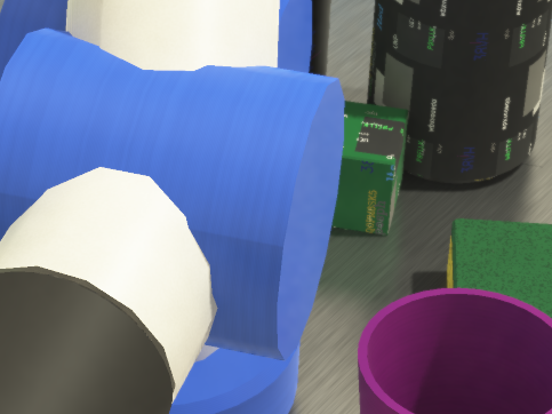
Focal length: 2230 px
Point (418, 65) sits 92 cm from the camera.
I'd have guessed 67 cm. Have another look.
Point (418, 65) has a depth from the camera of 92 cm.
